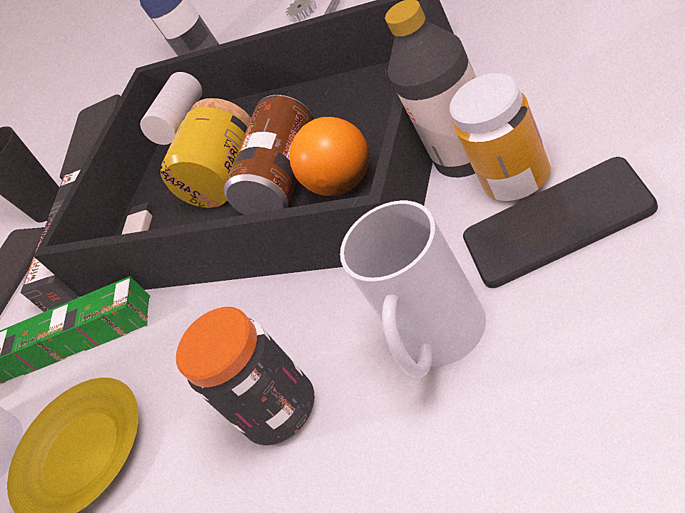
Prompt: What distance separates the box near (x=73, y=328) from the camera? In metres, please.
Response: About 0.802 m

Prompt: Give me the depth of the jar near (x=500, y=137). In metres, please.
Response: About 0.638 m

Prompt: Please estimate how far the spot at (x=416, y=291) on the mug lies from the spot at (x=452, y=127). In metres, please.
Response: About 0.2 m

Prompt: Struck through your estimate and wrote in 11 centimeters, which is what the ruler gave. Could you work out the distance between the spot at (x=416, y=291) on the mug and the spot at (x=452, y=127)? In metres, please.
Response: 0.11 m

